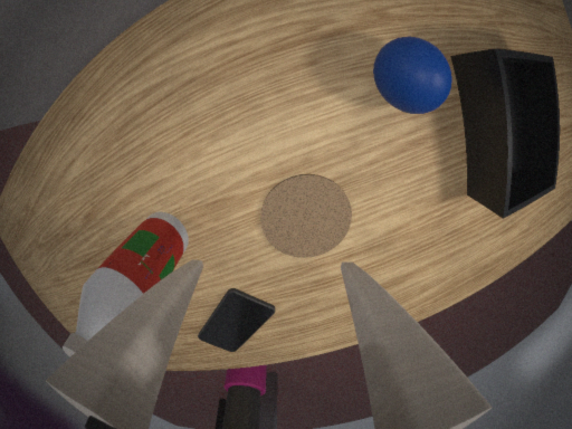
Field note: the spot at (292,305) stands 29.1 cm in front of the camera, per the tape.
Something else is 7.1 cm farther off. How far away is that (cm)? That comes to 36.2 cm.
